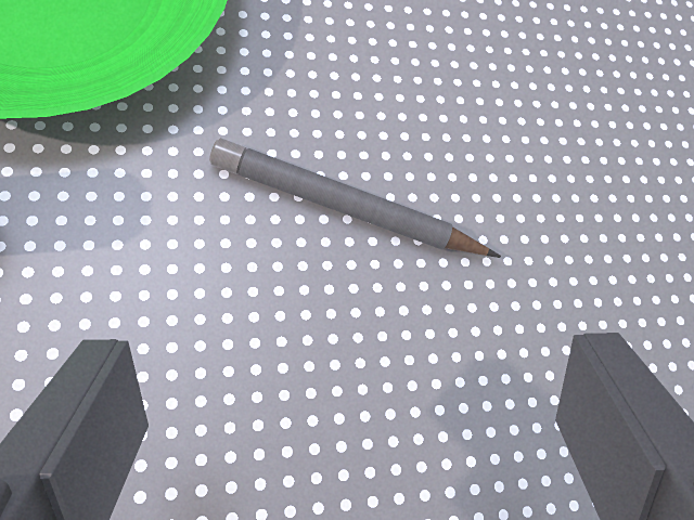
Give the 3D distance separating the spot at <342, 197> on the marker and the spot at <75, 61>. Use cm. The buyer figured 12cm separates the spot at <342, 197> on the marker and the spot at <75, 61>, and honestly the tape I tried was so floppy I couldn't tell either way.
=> 11.7
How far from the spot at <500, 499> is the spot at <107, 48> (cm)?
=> 22.9
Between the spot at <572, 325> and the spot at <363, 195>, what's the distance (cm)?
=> 10.2
